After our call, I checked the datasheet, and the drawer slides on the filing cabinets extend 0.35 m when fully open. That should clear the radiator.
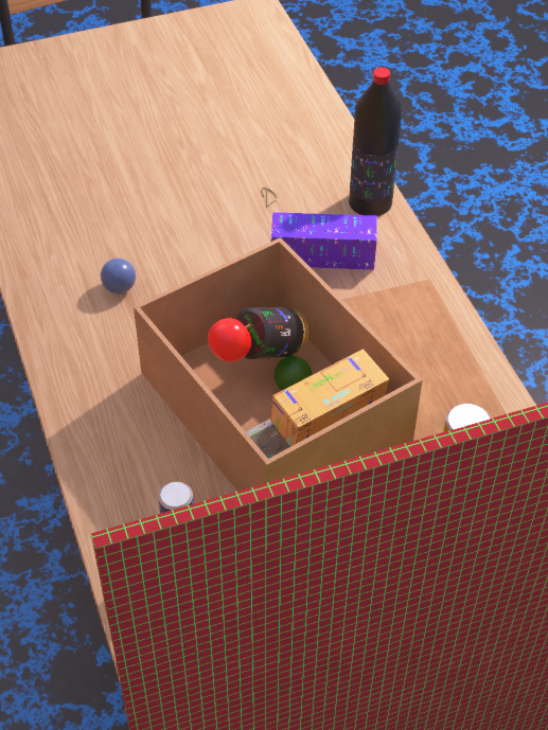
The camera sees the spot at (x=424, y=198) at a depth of 3.66 m.
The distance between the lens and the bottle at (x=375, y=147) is 2.36 m.
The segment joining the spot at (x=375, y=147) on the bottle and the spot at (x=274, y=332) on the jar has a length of 0.49 m.
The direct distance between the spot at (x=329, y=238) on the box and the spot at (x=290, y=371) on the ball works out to 0.33 m.
